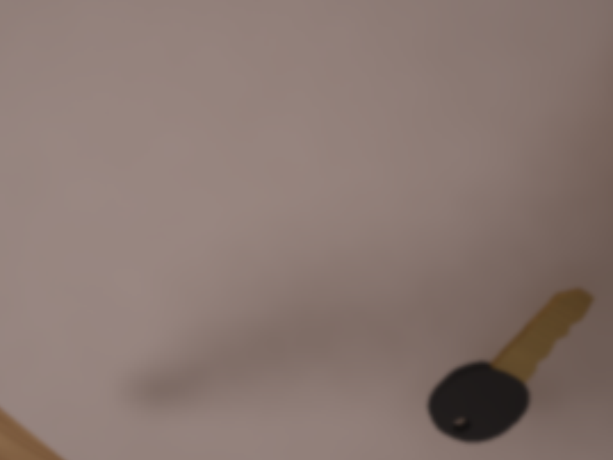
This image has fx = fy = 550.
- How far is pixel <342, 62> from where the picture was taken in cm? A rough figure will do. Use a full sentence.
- Seen from the camera, pixel <342, 62> lies at a depth of 10 cm.
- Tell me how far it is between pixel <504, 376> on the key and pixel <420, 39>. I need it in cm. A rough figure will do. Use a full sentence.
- The Euclidean distance from pixel <504, 376> on the key to pixel <420, 39> measures 7 cm.
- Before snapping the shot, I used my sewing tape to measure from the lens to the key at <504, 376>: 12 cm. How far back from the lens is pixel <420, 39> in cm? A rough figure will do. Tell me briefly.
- The z-distance from the camera to pixel <420, 39> is 10 cm.
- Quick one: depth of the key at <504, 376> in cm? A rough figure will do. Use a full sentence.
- The camera is separated from the key at <504, 376> by 12 cm.
